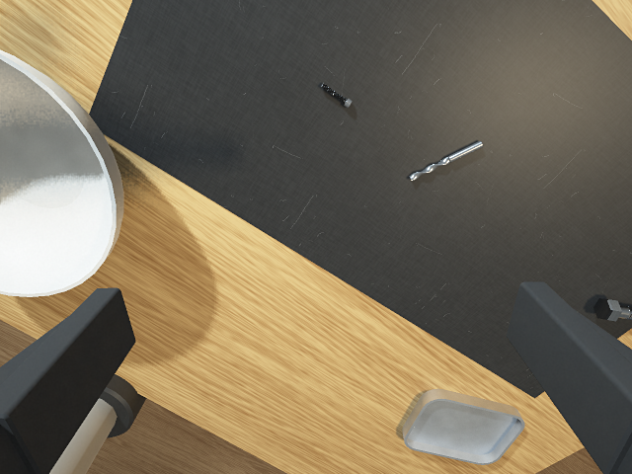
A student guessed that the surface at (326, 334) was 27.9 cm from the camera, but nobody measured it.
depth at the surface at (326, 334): 36.6 cm
